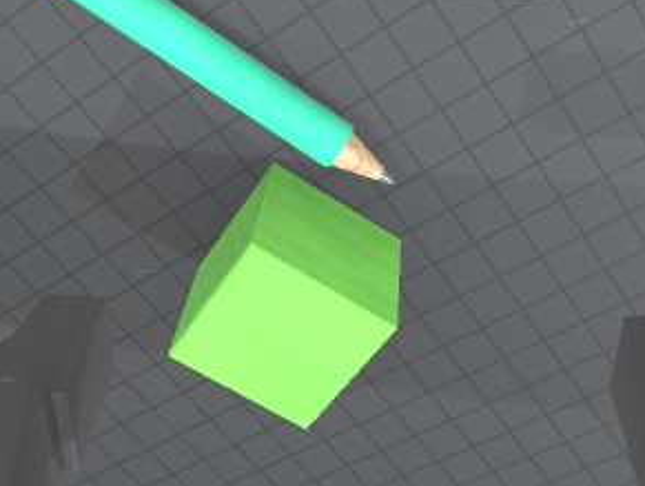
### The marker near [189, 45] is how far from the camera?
0.281 m

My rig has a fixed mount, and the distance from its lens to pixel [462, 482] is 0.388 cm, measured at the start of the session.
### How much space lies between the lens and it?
Roughly 0.388 m. The 0.388 cm figure must have the wrong number or unit.

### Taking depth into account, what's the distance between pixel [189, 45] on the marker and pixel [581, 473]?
0.229 m

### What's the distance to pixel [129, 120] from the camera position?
0.313 m

